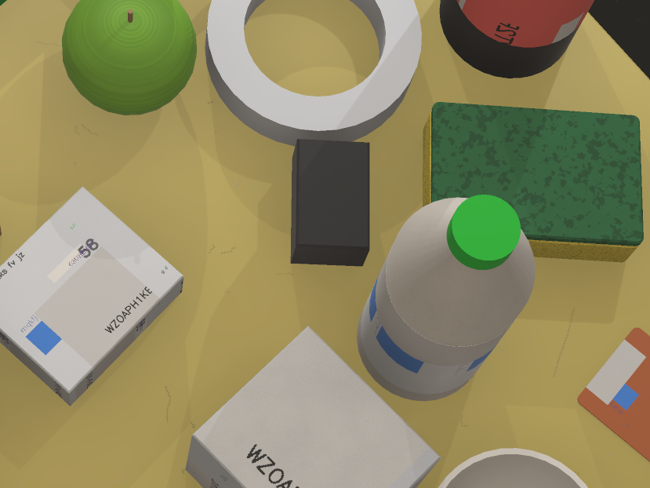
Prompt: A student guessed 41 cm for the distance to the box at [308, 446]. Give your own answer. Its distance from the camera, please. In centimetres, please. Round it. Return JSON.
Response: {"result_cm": 83}

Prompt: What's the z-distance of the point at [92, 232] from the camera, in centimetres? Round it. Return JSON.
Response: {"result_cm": 90}

